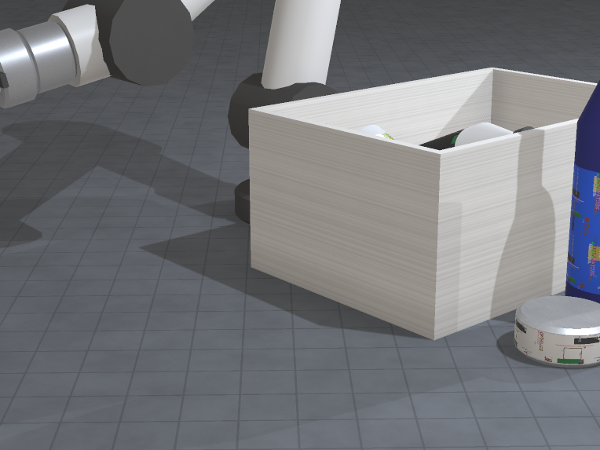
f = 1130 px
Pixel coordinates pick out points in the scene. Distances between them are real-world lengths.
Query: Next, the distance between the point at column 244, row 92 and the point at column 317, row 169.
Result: Looks like 291 millimetres.
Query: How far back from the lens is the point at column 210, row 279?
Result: Looks like 1156 millimetres.
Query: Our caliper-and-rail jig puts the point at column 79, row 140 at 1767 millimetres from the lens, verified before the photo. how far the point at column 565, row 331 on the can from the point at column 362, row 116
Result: It comes to 394 millimetres.
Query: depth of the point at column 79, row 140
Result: The stated value is 1767 millimetres.
